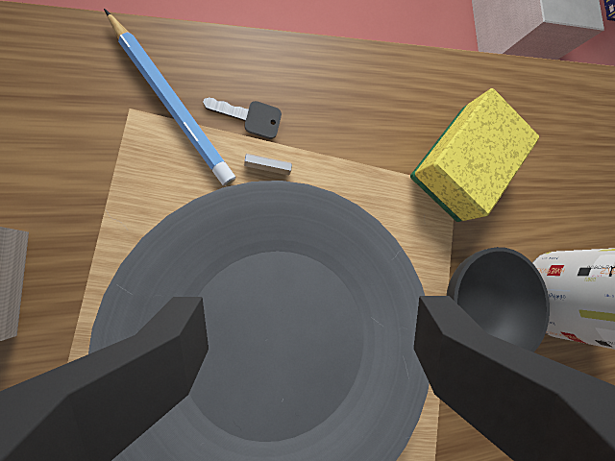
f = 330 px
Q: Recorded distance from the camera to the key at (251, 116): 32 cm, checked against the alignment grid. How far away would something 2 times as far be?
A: 64 cm
